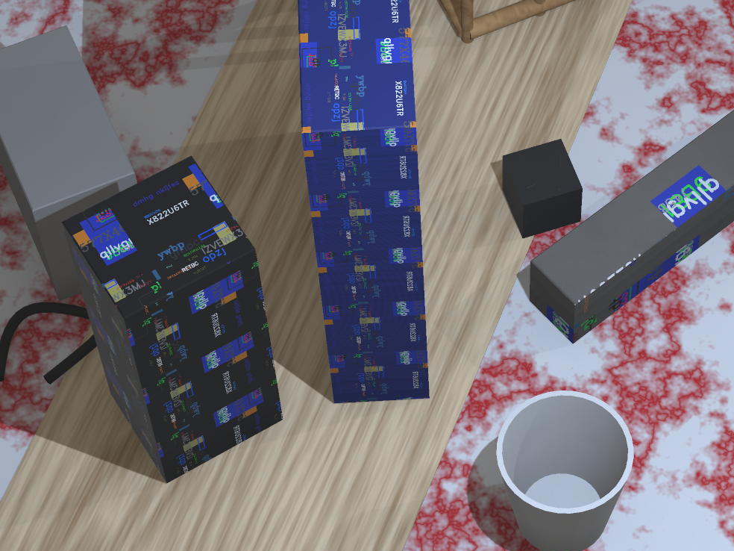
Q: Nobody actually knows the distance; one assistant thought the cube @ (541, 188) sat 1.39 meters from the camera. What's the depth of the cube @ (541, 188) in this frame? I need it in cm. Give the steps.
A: Physical size ~ 4.5 cm
Opposite edges: (506, 198), (577, 177)
Size in pixels = sqrt((577 - 506)**2 + (198 - 177)**2) = 74 px
Focal length ~ 2490 px
Distance = focal length * physical size / size in pixels = 2490 * 4.5 / 74 = 151.4 cm
